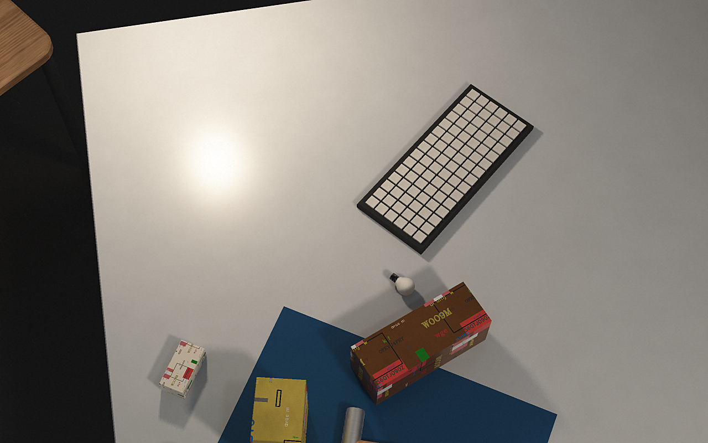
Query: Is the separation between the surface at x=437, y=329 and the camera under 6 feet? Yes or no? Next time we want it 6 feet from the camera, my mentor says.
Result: Yes.
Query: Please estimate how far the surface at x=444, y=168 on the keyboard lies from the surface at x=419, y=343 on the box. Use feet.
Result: Estimated: 1 foot.
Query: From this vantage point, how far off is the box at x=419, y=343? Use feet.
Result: It's roughly 5 feet from the lens.
